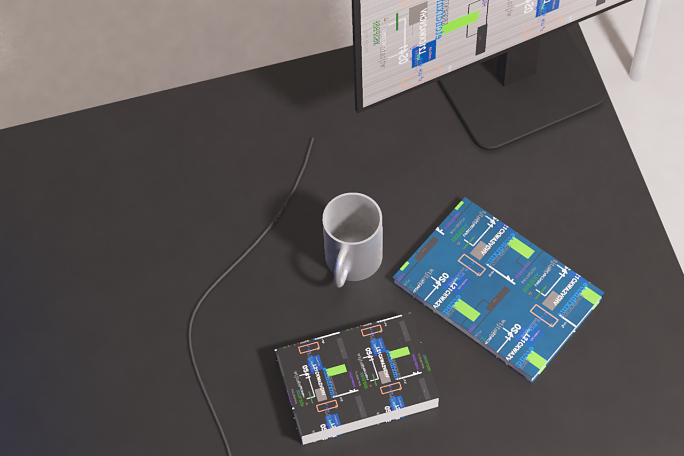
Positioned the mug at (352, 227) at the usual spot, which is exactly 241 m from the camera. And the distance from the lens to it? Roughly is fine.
I think there's been a mix-up: it looks like 241 cm, not 241 m.
